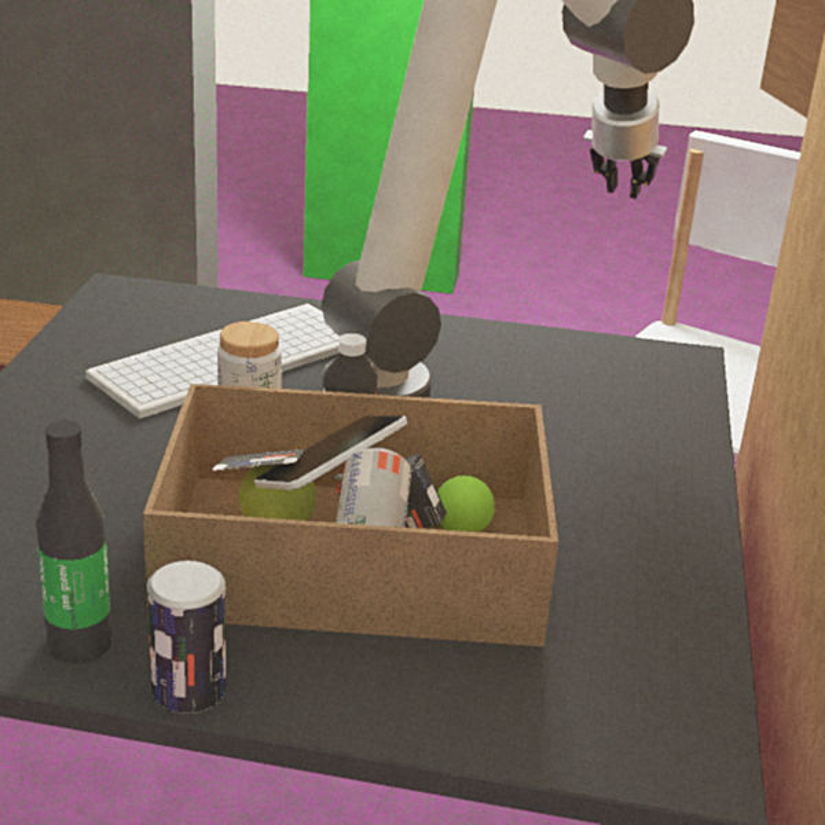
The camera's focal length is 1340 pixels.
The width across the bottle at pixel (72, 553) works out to 2 inches.
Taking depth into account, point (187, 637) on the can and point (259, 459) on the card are 11 inches apart.
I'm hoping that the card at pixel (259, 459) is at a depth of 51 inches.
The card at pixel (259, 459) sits 54 inches from the camera.
